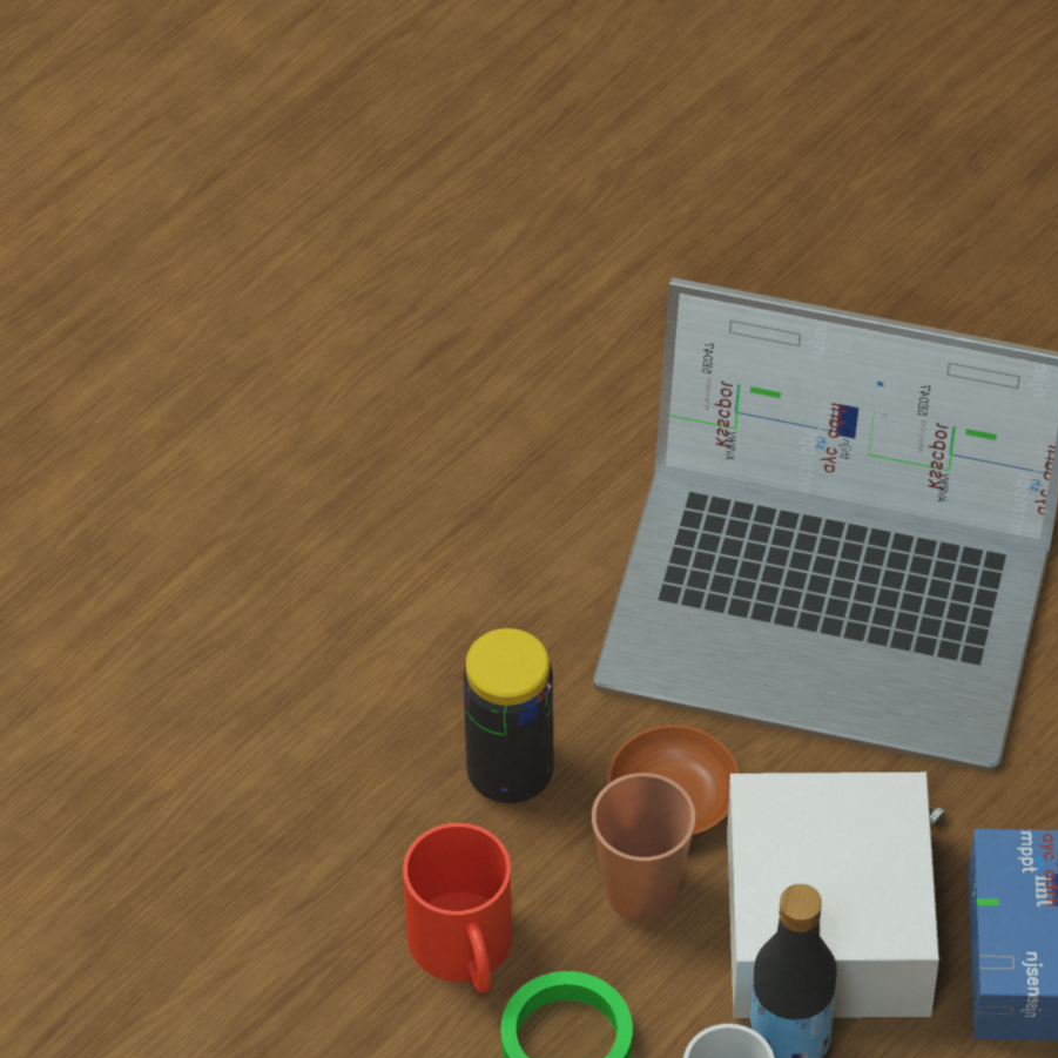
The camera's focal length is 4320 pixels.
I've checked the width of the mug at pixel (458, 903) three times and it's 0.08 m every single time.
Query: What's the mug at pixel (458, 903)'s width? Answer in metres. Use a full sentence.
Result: Edge to edge, the mug at pixel (458, 903) spans 0.08 m.
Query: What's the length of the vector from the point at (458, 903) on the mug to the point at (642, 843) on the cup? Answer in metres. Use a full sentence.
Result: A string stretched from the point at (458, 903) on the mug to the point at (642, 843) on the cup would measure 0.15 m.
